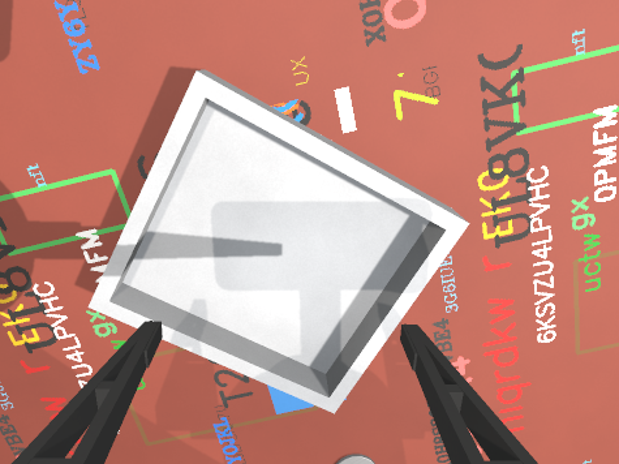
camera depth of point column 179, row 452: 22.8 cm
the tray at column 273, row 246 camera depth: 19 cm
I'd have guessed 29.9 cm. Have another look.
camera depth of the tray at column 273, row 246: 19 cm
